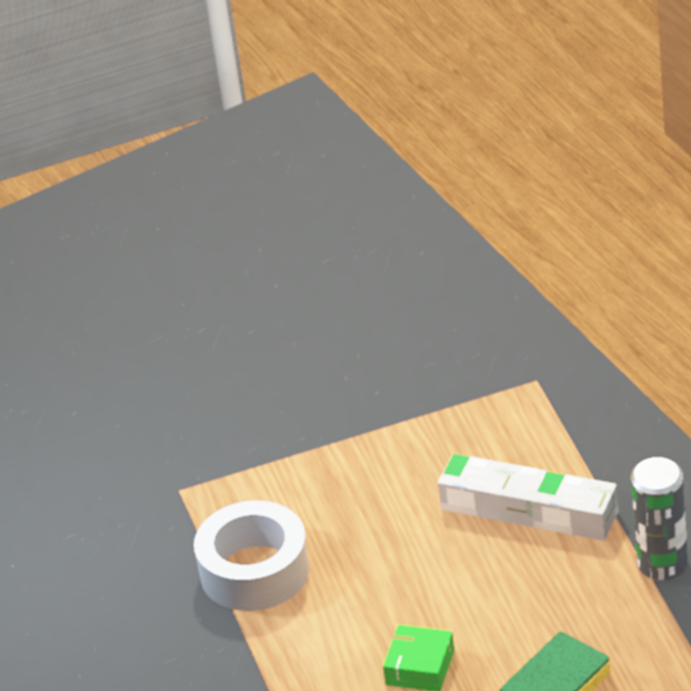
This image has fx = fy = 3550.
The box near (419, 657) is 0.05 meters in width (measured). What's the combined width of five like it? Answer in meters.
0.25
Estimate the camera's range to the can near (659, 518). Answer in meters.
2.84
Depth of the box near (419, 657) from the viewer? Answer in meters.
2.82
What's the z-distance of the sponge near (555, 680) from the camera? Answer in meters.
2.79
